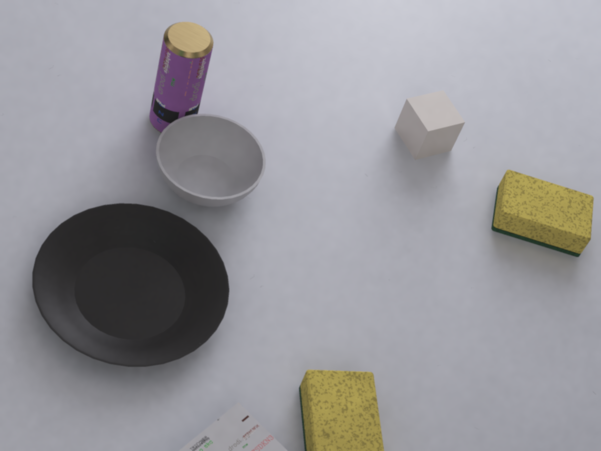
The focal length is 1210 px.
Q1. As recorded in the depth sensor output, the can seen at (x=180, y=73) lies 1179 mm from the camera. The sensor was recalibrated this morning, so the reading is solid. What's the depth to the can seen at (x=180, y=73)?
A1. 1179 mm.

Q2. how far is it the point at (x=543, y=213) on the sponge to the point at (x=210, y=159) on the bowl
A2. Approximately 350 mm.

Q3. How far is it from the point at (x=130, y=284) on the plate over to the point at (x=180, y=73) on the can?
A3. Approximately 213 mm.

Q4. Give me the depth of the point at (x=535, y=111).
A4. Approximately 1399 mm.

